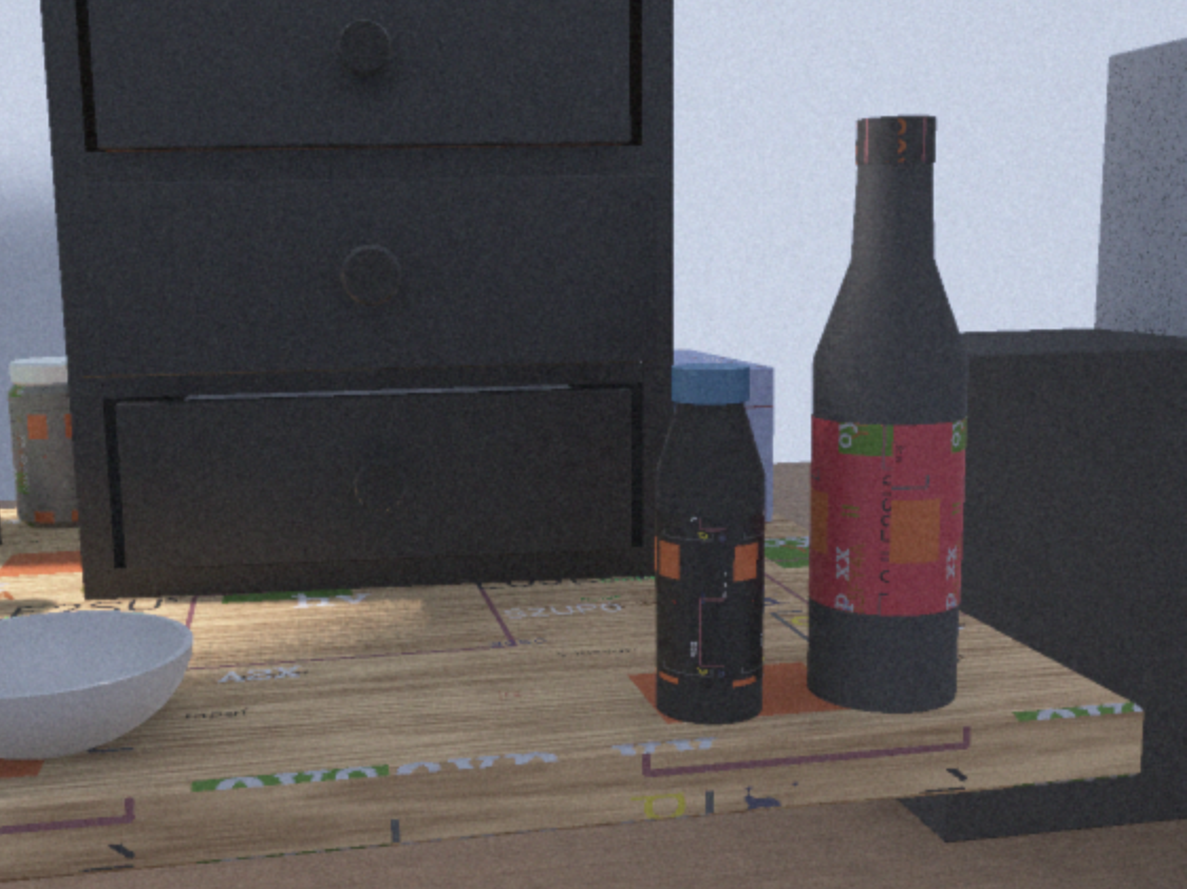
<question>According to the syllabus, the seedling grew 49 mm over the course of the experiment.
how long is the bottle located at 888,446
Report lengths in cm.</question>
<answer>23.1 cm</answer>
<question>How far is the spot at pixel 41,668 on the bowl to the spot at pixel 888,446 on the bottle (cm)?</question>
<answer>35.7 cm</answer>
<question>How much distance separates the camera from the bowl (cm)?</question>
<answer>55.1 cm</answer>
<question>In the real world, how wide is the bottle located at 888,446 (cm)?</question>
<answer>5.8 cm</answer>
